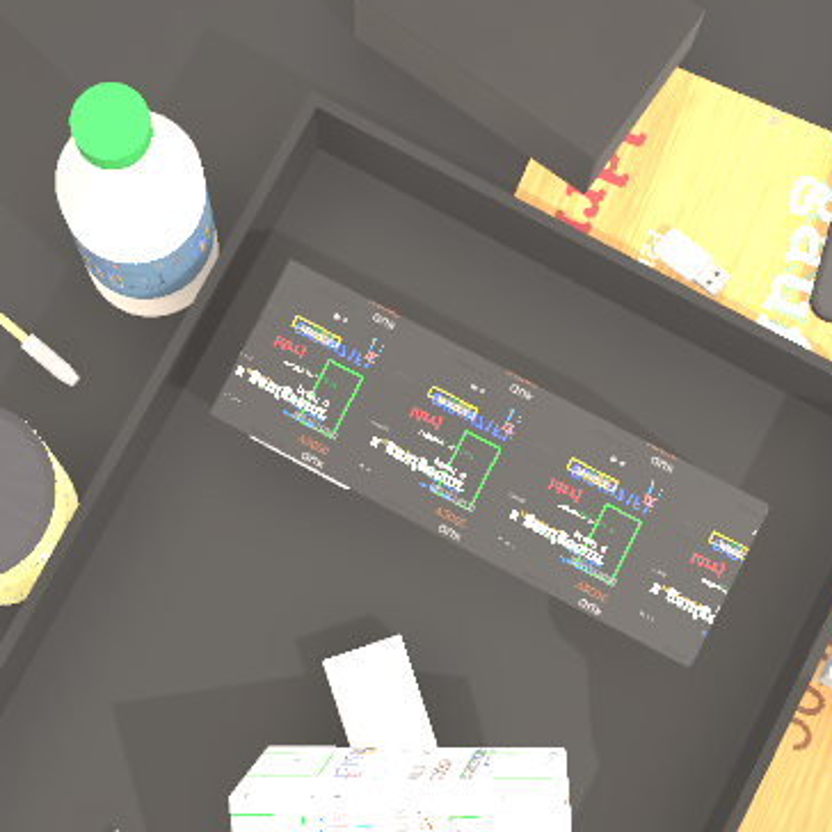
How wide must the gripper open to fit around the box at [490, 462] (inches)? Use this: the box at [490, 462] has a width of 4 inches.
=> 4
